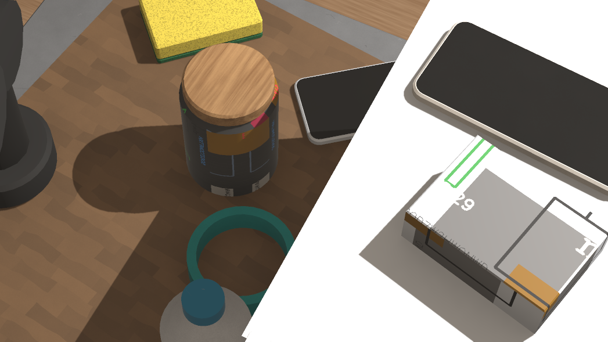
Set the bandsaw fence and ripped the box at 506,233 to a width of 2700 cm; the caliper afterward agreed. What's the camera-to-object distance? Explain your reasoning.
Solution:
2700 cm can't be right, so I'll go by the picture.
Actual size: about 9.6 cm
Edges: (436, 178), (576, 282)
Apparent size = sqrt((576 - 436)^2 + (282 - 178)^2) = 174 px
Focal length: about 1180 px
Depth = focal length * actual size / apparent size = 1180 * 9.6 / 174 = 65.1 cm
